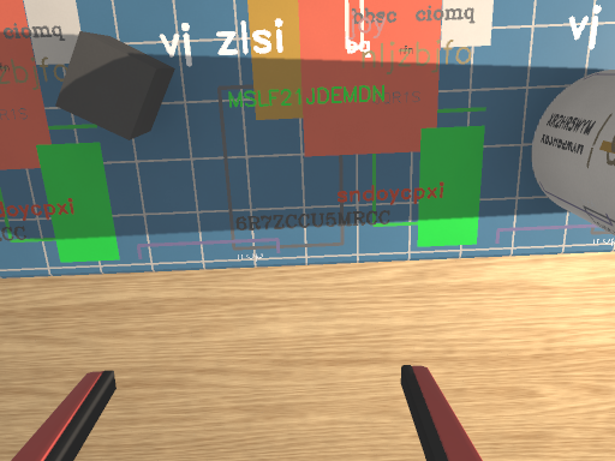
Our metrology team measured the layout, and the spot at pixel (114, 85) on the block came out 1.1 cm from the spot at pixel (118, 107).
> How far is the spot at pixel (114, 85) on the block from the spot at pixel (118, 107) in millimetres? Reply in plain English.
Going straight from the spot at pixel (114, 85) on the block to the spot at pixel (118, 107) covers 11mm.
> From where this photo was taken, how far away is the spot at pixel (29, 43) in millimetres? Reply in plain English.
Measured from the camera, the spot at pixel (29, 43) is 291mm away.
